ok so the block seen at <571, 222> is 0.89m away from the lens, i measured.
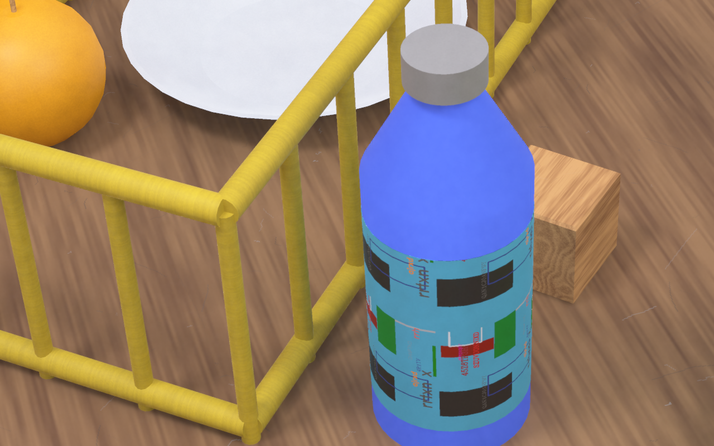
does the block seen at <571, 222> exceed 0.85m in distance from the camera yep
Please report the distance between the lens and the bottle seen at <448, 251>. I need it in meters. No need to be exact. 0.77m
